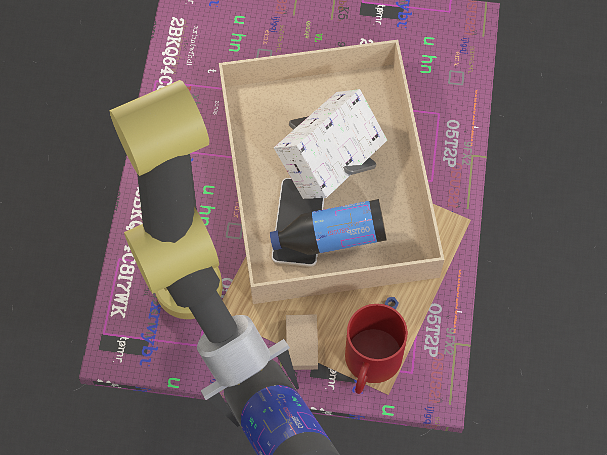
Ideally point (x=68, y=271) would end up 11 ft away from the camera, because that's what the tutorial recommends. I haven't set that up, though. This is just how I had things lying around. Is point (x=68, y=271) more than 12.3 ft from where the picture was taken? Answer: no
